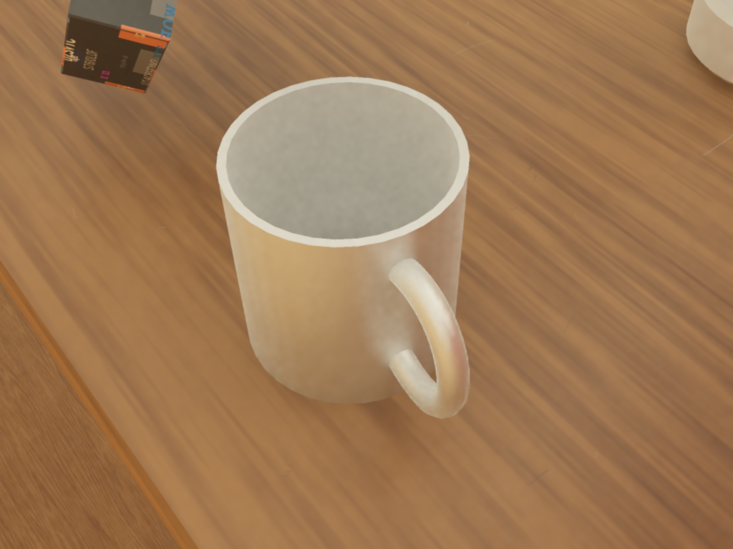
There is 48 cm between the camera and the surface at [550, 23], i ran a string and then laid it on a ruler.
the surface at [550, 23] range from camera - 48 cm
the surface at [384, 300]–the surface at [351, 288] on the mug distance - 1.4 cm
